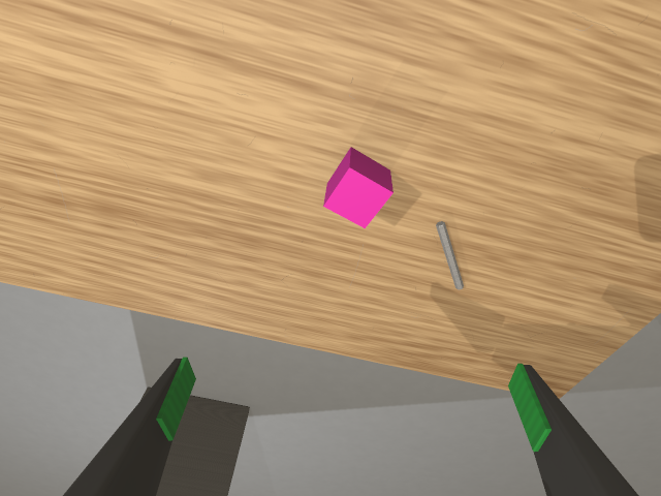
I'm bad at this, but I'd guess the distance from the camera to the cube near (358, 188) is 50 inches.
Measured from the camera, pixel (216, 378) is 65.2 inches away.
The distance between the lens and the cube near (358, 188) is 8 inches.
